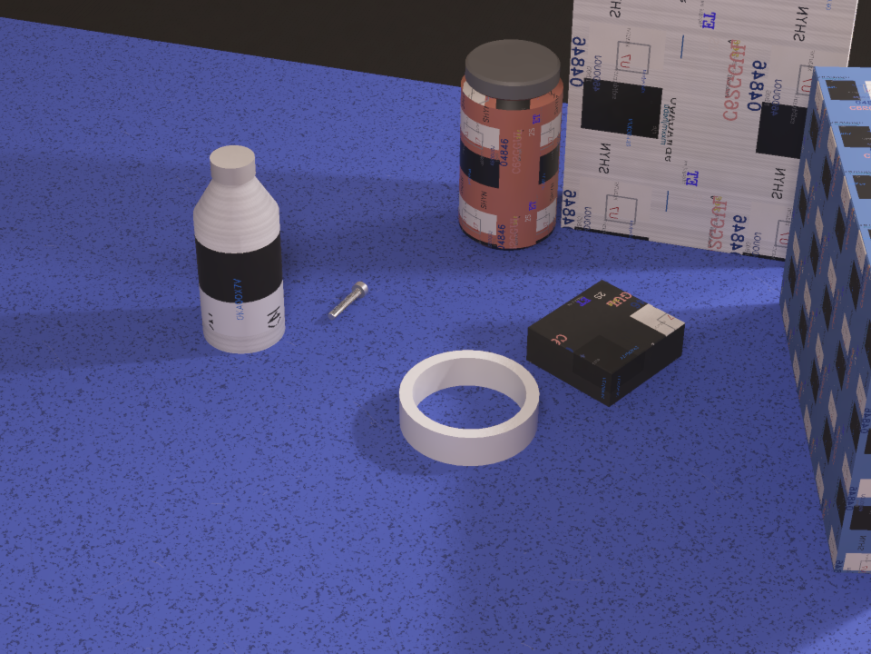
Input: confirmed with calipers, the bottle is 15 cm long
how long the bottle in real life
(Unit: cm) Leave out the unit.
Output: 15
